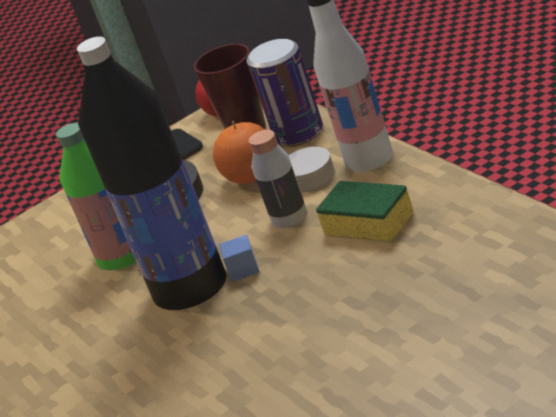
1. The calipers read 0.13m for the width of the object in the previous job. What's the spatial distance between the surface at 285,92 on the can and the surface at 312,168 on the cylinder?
About 0.12m
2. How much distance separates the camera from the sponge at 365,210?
About 1.55m
